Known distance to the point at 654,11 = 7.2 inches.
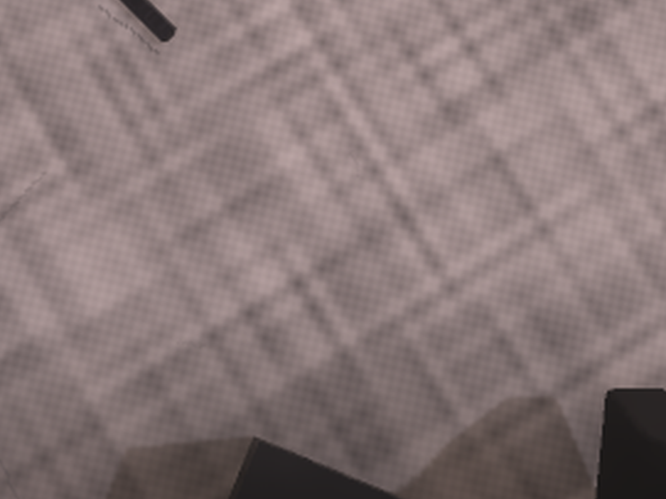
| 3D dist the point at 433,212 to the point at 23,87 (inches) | 3 |
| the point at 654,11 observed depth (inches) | 7.2 |
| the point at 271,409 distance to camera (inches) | 6.4 |
